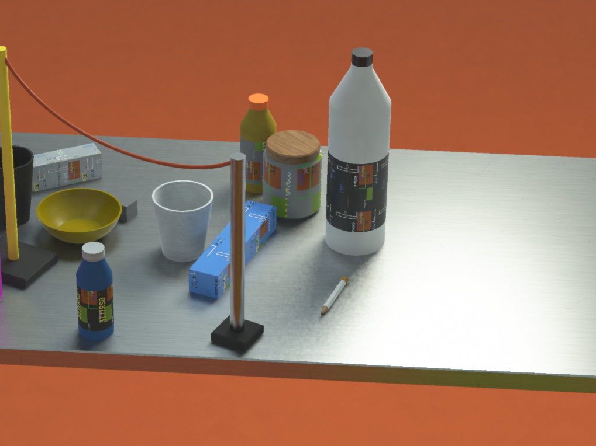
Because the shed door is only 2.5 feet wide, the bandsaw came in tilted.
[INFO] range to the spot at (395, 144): 16.9 feet
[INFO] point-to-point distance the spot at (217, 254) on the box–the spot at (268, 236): 0.4 feet
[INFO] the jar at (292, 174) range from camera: 10.4 feet
